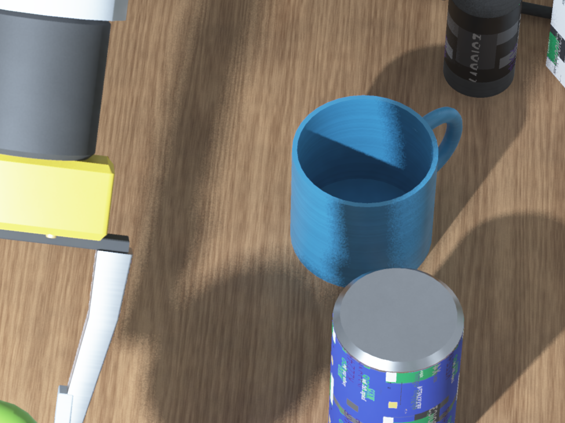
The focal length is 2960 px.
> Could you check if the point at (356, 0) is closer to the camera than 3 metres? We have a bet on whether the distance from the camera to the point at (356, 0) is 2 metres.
yes
